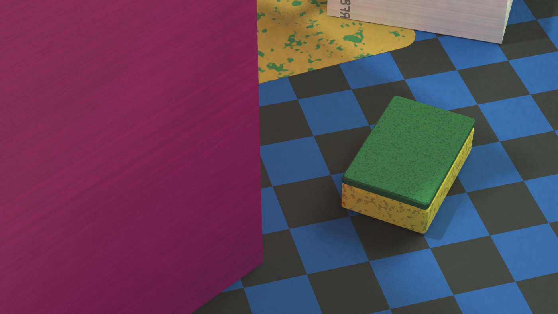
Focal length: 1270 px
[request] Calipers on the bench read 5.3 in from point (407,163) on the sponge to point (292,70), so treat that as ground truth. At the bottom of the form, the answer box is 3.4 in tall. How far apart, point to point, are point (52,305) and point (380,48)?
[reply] approximately 13.3 in
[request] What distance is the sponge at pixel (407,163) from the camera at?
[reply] approximately 28.5 in
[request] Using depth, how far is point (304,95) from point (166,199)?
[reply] approximately 8.6 in
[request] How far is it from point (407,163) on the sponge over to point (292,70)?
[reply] 5.3 in
